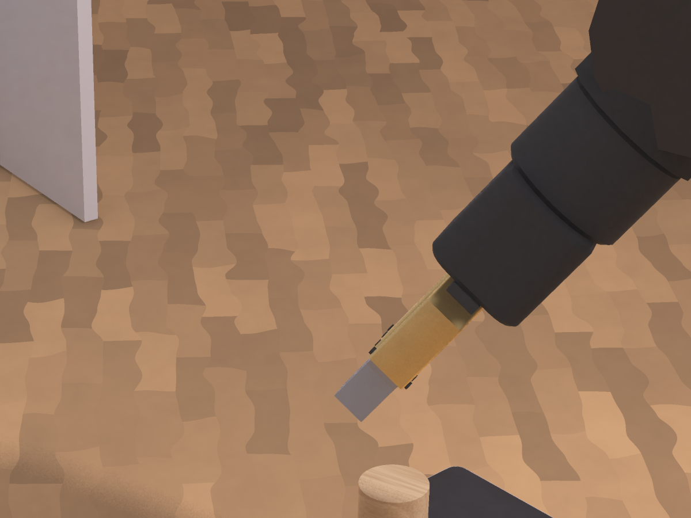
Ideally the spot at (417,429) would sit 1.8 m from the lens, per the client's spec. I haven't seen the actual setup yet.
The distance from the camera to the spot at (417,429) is 1.57 m.
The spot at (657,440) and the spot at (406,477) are 0.28 m apart.
